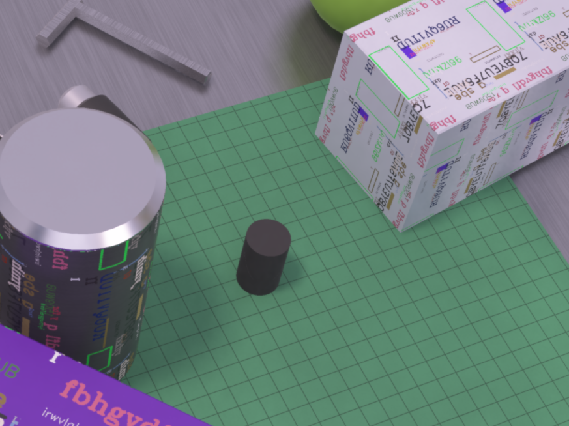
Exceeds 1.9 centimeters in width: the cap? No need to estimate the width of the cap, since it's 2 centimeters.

Yes.

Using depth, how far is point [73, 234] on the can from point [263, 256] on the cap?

14.5 centimeters.

